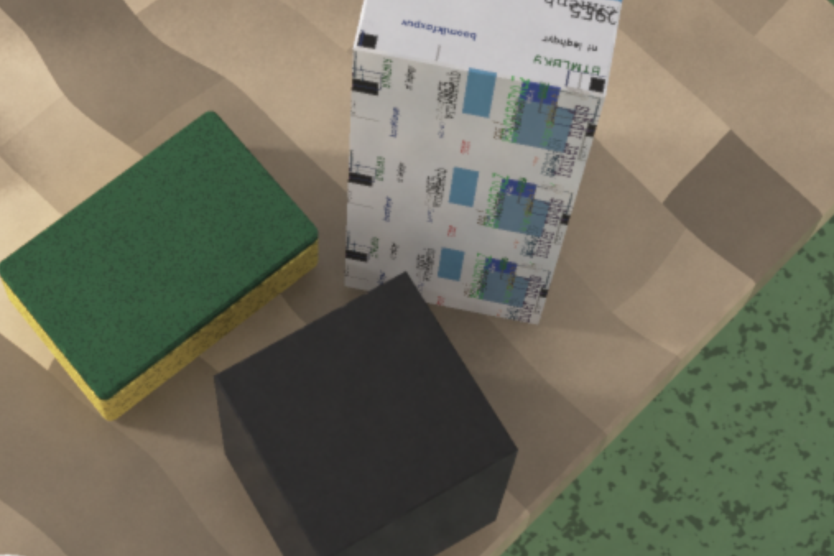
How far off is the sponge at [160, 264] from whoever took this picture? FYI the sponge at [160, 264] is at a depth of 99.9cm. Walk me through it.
Distance ≈ 99.9 cm (given)
So the depth is 99.9 cm.
